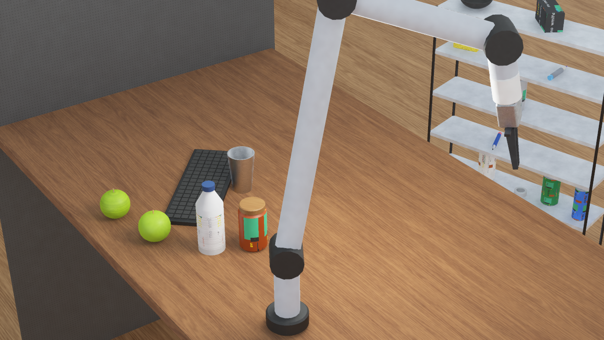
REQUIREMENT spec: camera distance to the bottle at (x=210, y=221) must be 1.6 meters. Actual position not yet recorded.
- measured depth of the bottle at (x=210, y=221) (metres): 2.47
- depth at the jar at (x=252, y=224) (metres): 2.48
